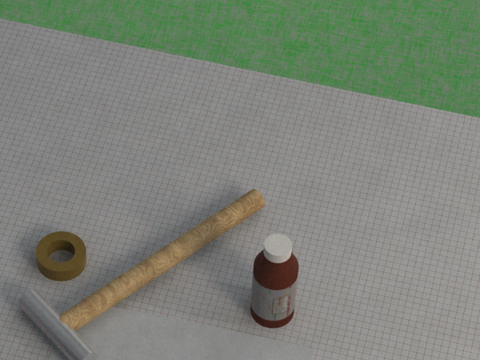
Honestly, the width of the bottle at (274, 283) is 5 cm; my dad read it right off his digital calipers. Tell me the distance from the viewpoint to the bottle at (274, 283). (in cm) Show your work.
True span ≈ 5.0 cm (your figure)
Edge pixels: (252, 278), (296, 282)
Span in the image = sqrt((296 - 252)^2 + (282 - 278)^2) = 44 px
Focal length ≈ 1890 px
Depth = focal length * true span / span in the image = 1890 * 5.0 / 44 = 214.8 cm
